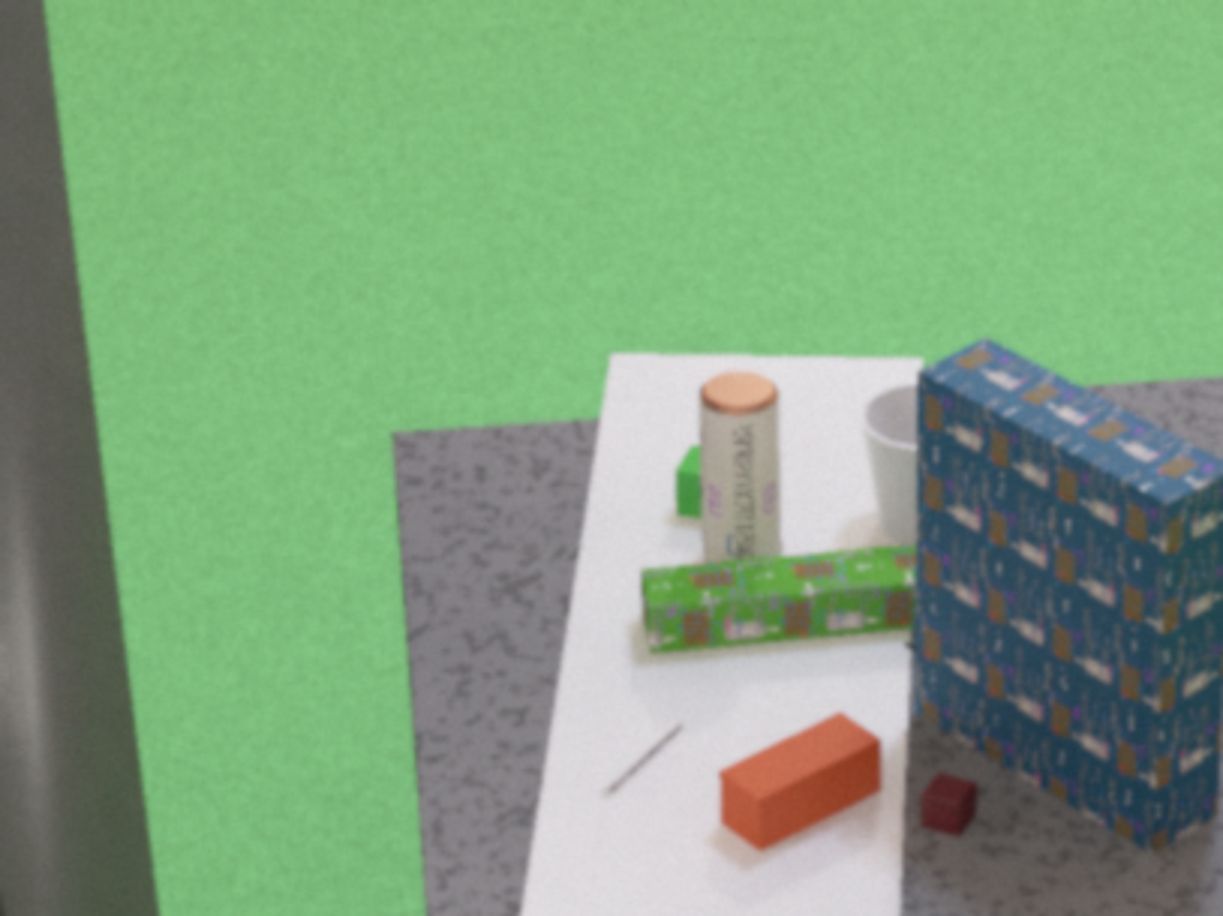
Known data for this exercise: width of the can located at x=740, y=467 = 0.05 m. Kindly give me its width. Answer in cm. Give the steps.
Physical size = 5.0 cm (from the question)
No estimate is needed, so the answer is 5.0 cm.
